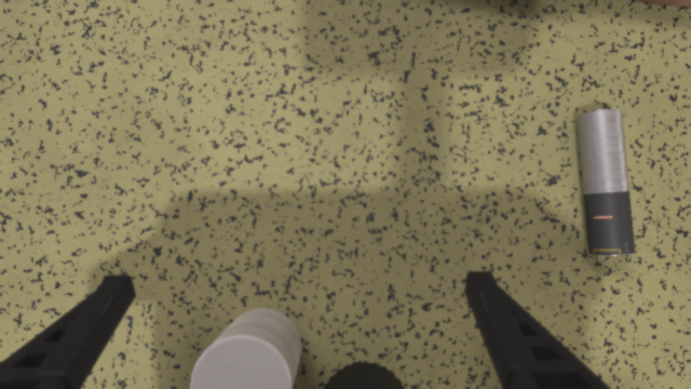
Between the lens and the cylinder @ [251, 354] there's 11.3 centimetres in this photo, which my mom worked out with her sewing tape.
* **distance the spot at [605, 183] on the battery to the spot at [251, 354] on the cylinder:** 11.6 centimetres
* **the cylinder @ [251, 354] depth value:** 11.3 centimetres
